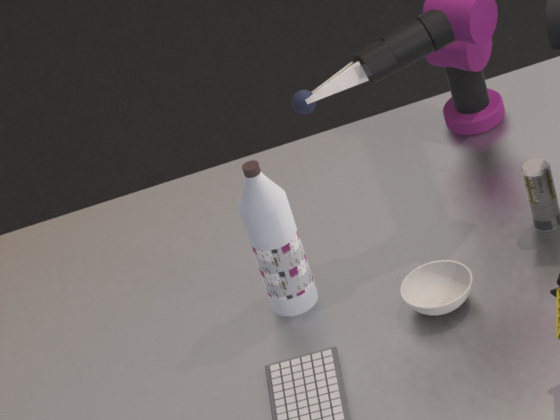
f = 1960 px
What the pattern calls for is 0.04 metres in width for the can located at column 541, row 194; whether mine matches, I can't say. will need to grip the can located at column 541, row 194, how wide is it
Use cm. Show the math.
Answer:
Depth ≈ 352.8 cm
Edge pixels: (527, 197), (554, 191)
Size in pixels = √((554 − 527)² + (197 − 191)²) = 28 px
Actual size = depth × size in pixels ÷ focal length = 352.8 × 28 ÷ 1960 = 5.0 cm
